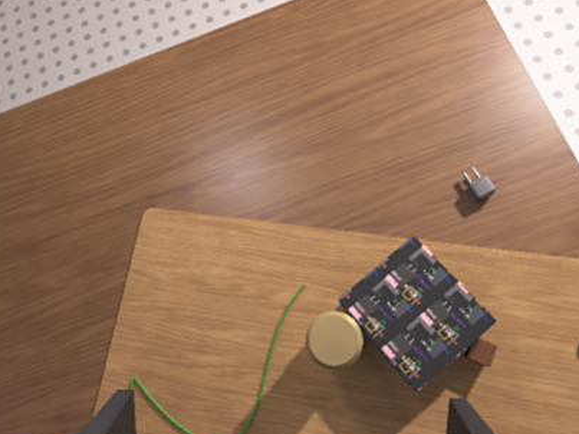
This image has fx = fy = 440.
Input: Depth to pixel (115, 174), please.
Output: I'd say 650 millimeters.
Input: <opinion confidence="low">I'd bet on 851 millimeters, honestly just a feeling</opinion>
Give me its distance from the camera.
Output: It's about 650 millimeters away.
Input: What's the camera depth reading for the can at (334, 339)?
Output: It's 407 millimeters away.
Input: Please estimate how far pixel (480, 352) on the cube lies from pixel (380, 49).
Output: Approximately 425 millimeters.
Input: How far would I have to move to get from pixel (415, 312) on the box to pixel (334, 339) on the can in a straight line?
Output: They're about 118 millimeters apart.
